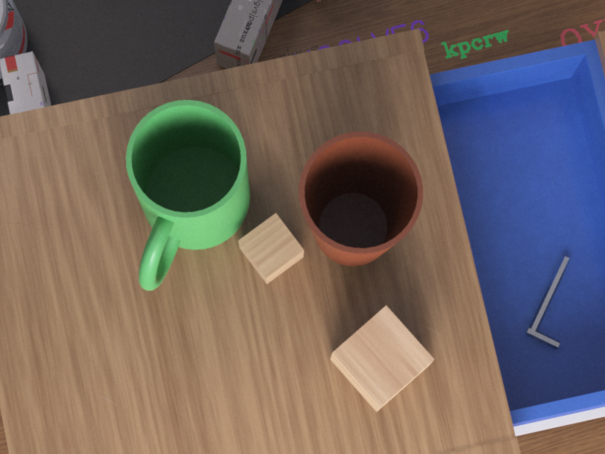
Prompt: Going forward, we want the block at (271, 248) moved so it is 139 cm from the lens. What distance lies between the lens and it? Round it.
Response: approximately 103 cm

